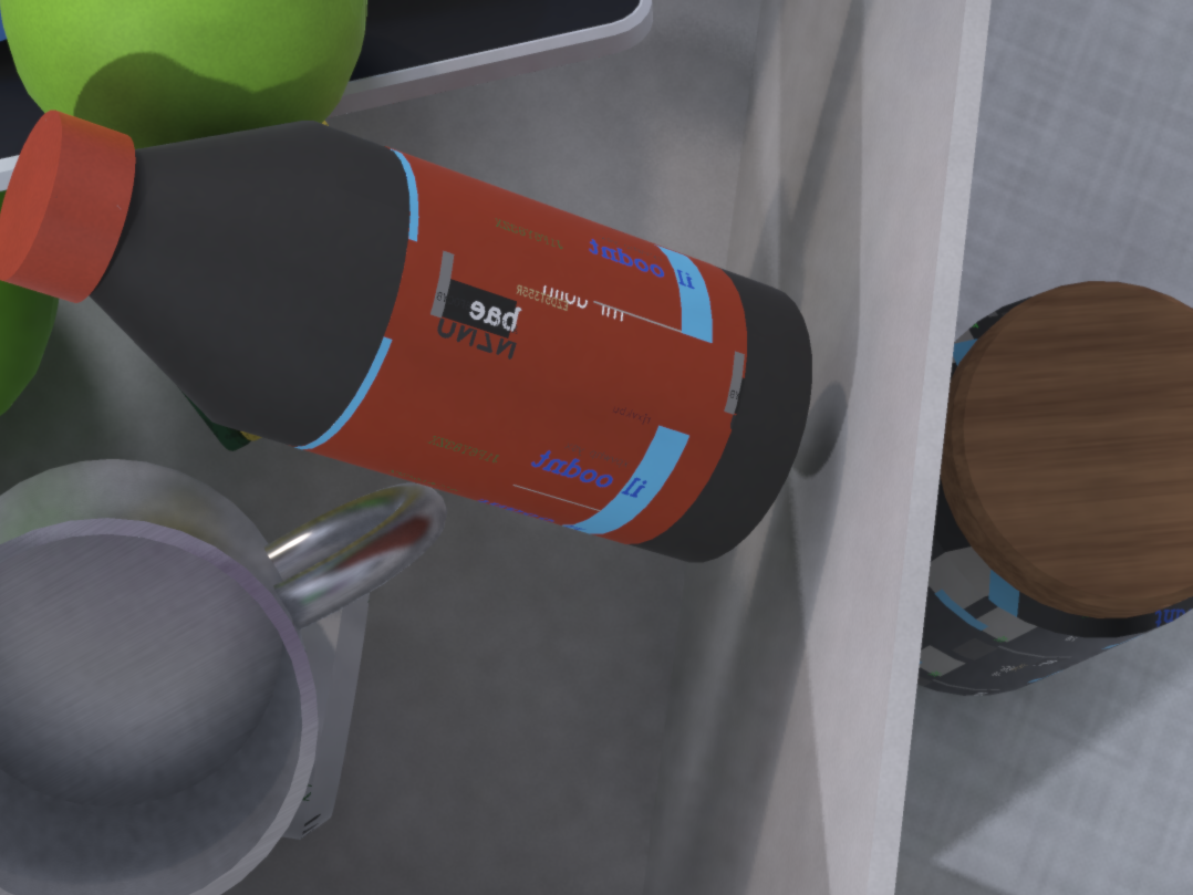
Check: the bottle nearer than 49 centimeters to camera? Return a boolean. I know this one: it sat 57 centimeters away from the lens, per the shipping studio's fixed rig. False.
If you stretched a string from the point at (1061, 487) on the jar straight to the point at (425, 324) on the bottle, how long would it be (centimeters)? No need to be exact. About 23 centimeters.
